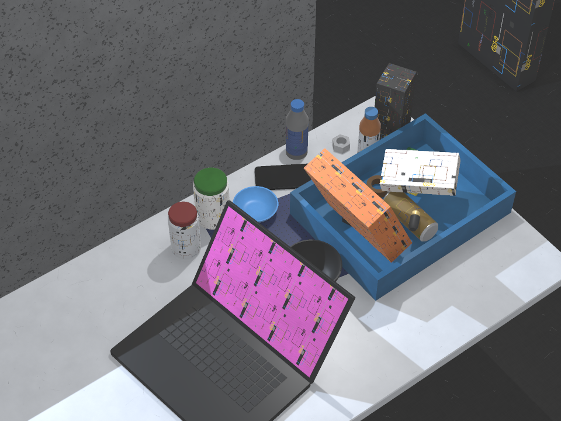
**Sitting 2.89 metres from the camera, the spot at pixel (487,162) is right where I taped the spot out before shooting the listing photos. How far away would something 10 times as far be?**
28.9 metres

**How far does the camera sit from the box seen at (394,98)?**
2.05 metres

